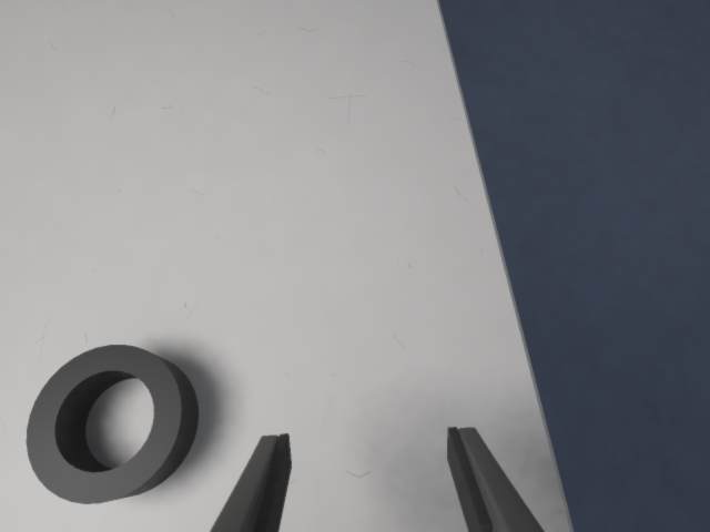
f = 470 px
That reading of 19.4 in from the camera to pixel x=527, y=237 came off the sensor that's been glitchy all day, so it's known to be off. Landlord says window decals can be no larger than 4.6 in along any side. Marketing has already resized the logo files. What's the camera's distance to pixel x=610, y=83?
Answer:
54.7 in
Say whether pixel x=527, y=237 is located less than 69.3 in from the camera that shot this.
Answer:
yes
